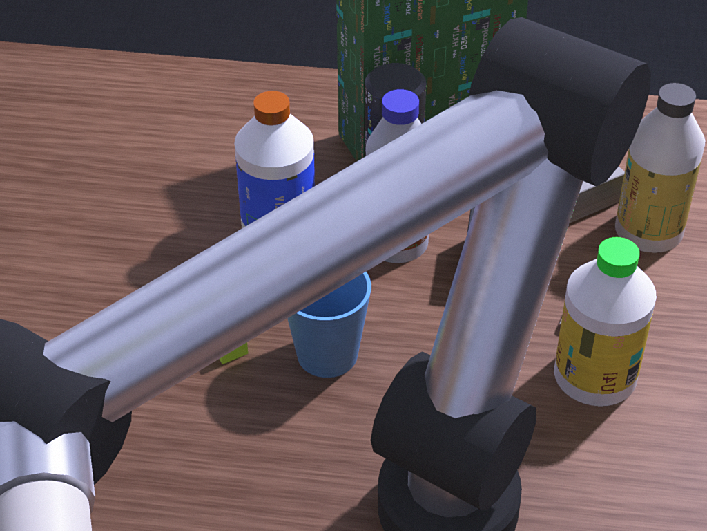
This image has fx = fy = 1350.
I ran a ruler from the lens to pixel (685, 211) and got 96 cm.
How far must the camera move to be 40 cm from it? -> 56 cm
